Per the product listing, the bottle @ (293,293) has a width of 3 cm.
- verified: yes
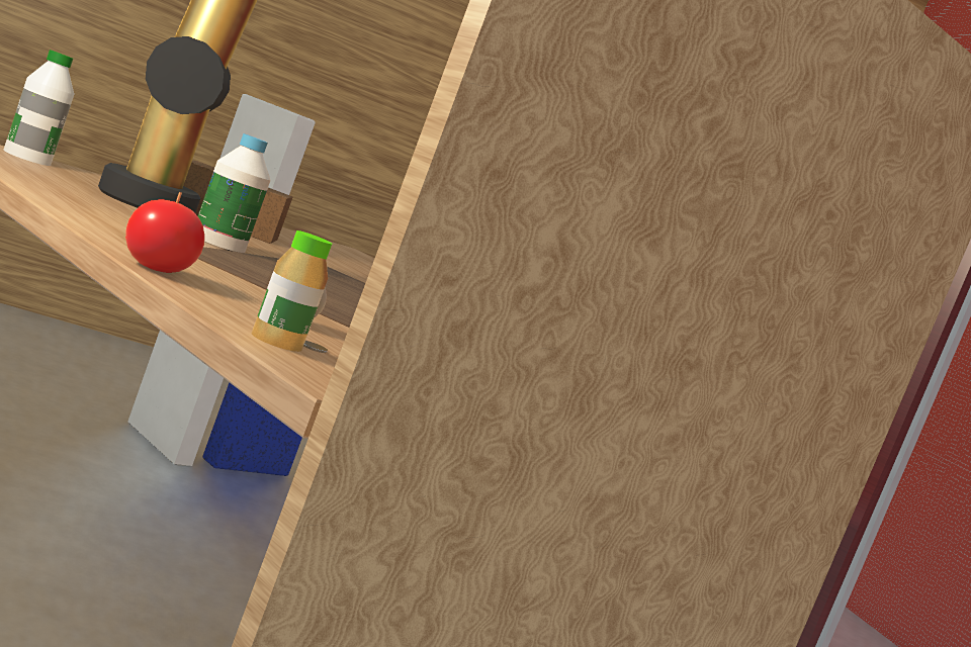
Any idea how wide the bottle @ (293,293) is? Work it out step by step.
Real size = 3.0 cm (from the question)
So the width is 3.0 cm.
